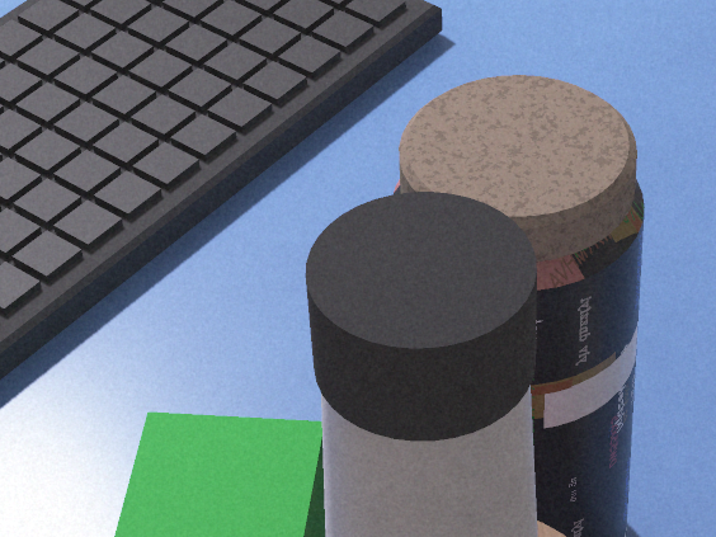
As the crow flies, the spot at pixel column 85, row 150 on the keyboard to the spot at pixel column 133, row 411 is 113 millimetres.
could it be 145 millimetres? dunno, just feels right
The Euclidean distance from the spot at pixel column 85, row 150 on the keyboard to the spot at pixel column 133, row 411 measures 113 millimetres.
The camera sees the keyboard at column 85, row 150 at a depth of 753 millimetres.
